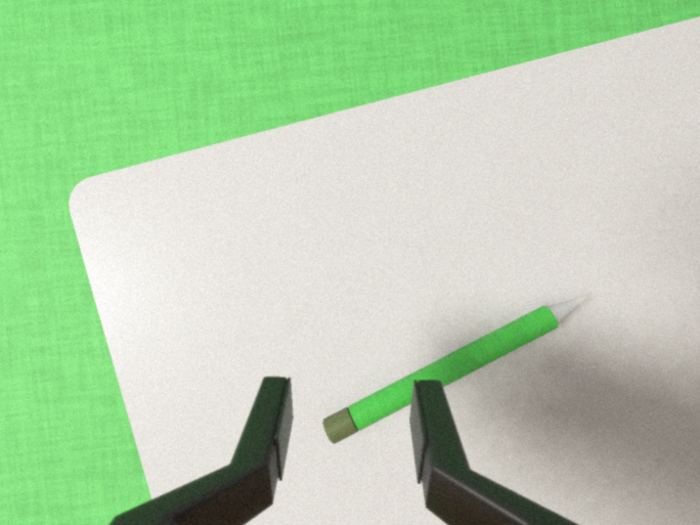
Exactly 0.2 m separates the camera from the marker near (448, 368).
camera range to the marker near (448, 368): 0.2 m.
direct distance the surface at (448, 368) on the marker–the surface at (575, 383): 0.07 m.
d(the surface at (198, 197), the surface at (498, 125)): 0.16 m.
